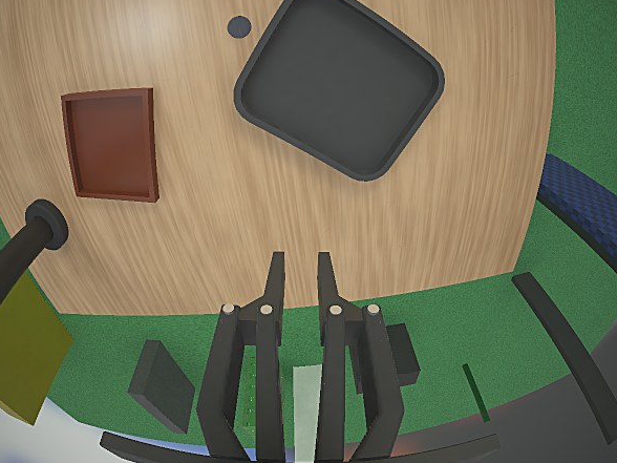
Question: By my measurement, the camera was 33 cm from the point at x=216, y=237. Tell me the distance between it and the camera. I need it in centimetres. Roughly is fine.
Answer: 33 cm

